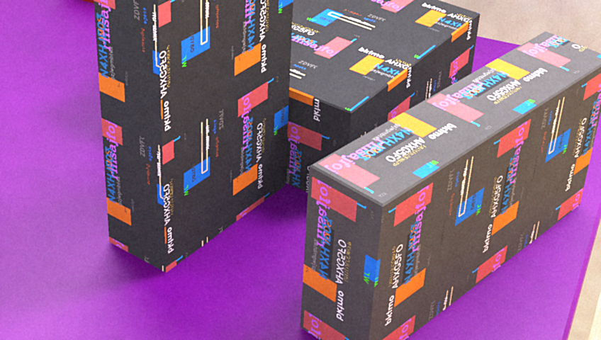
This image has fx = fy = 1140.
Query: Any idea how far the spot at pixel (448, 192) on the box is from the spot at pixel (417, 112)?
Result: 4.3 cm
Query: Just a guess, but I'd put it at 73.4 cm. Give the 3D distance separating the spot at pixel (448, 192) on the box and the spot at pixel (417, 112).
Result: 4.3 cm
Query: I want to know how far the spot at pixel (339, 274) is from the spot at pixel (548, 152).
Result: 13.3 cm
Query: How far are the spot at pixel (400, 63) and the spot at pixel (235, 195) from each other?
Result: 11.6 cm
